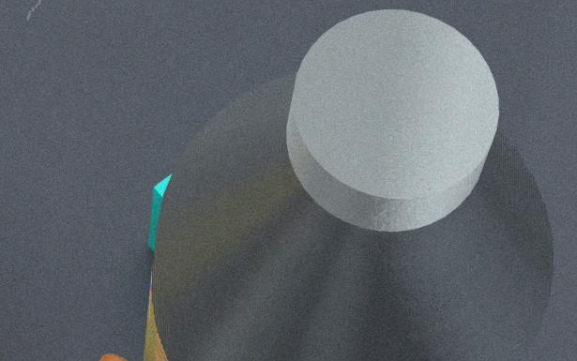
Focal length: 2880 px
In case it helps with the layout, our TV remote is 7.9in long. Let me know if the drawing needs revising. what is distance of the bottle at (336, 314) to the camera 17.4in
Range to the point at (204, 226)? 18in
